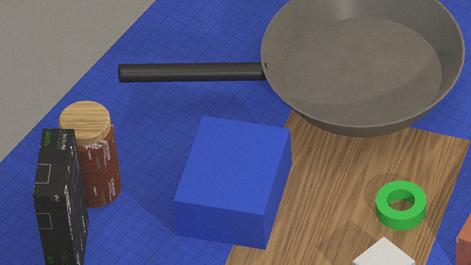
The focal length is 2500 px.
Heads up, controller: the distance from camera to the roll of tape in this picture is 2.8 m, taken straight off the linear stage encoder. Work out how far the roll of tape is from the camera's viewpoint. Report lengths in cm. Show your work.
Depth = 280.0 cm (given)
Answer: 280.0 cm
